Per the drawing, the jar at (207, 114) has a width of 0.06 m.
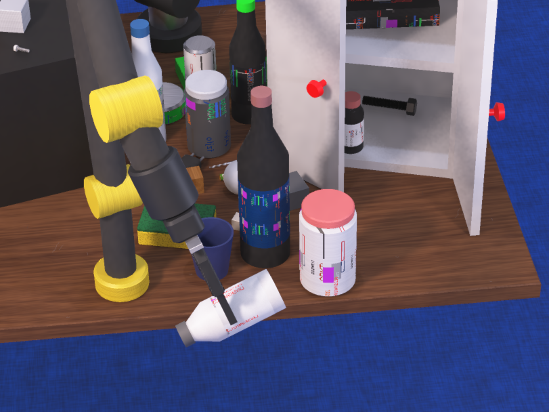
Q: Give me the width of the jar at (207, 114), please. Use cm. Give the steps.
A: Real span = 6.0 cm (given)
So the width is 6.0 cm.
